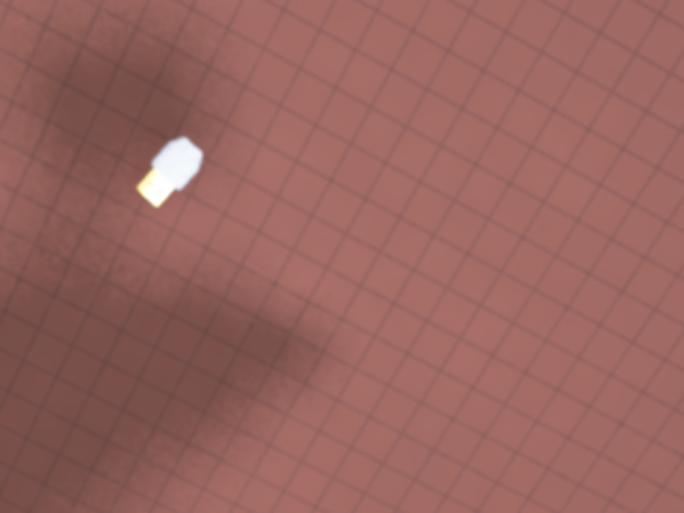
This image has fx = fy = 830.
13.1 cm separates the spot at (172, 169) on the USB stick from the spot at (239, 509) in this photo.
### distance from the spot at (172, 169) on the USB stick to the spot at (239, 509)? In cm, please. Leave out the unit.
13.1

